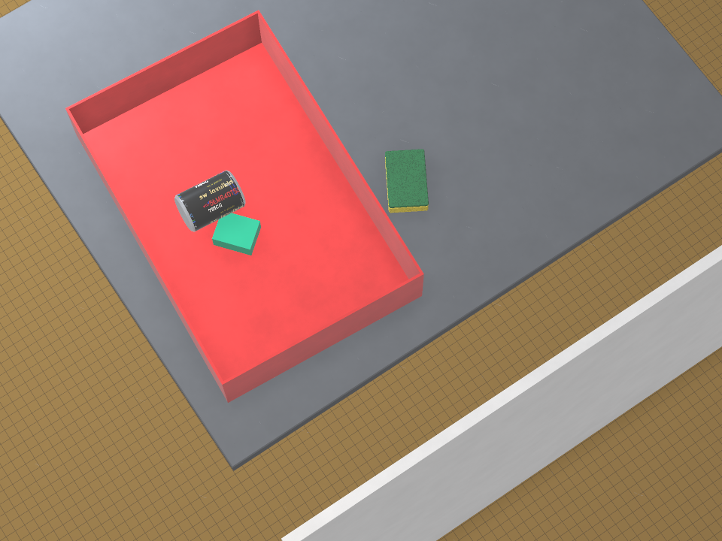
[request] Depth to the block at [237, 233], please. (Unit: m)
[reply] 2.93 m.
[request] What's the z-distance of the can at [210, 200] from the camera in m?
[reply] 2.88 m.
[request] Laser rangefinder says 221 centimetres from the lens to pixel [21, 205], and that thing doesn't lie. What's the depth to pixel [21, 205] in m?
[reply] 2.21 m.
